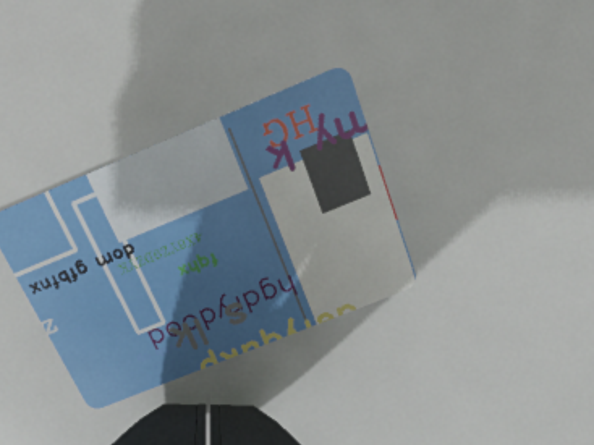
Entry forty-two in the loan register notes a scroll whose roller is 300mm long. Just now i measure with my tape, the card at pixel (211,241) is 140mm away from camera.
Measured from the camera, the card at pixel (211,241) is 140mm away.
